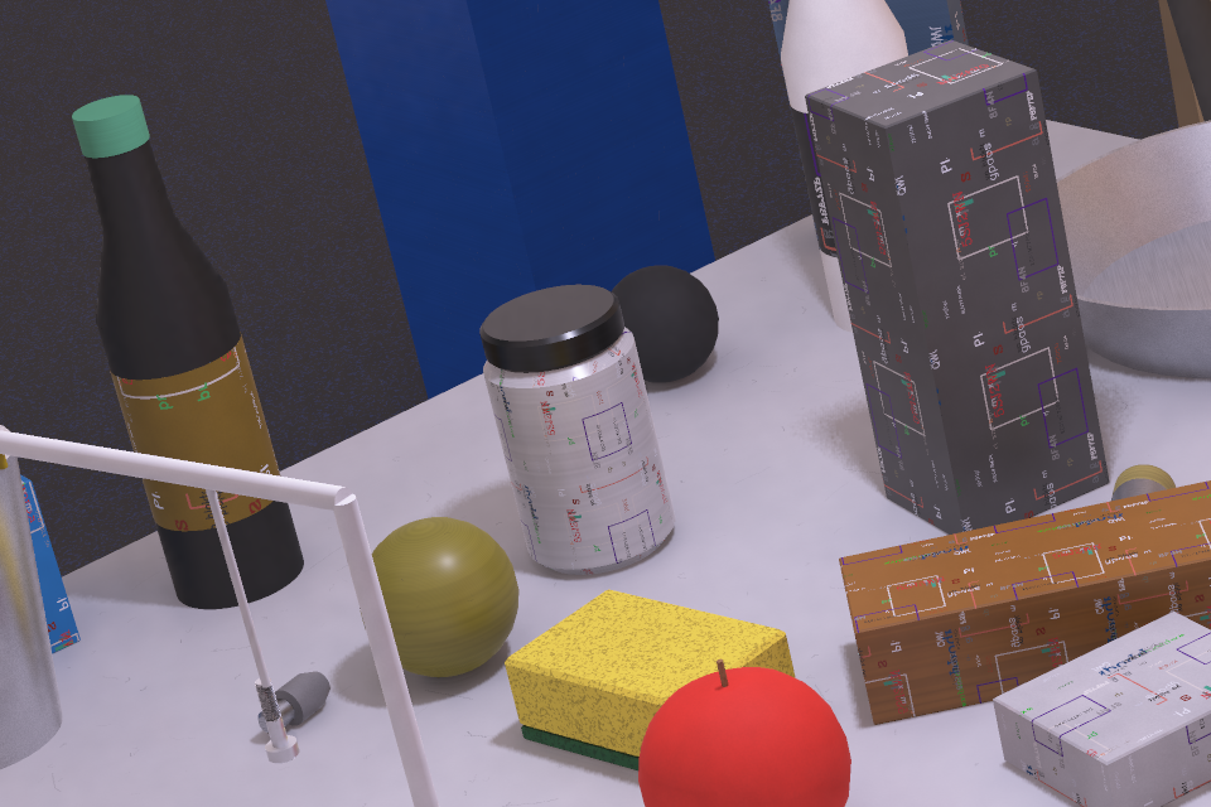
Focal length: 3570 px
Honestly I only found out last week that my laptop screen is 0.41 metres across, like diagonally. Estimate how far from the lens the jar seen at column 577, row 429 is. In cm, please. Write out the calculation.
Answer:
True span ≈ 12.5 cm
Edge pixels: (542, 290), (612, 569)
Apparent span = √((612 − 542)² + (569 − 290)²) = 288 px
Depth = focal length × true span / apparent span = 3570 × 12.5 / 288 = 154.9 cm
